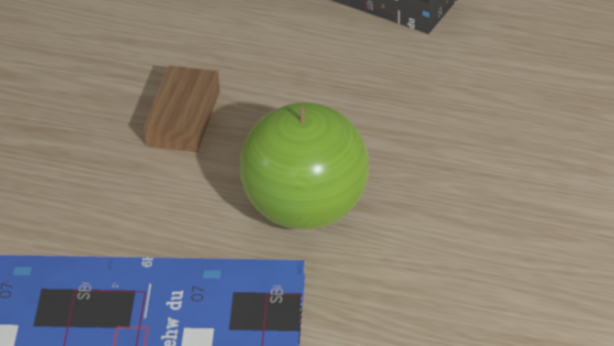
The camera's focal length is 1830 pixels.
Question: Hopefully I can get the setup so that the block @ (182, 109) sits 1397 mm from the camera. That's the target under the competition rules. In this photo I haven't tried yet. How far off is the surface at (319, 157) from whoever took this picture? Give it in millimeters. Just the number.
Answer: 1007

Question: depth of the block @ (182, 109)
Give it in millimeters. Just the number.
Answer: 1105

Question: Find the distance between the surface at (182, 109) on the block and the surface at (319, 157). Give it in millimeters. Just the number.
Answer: 131

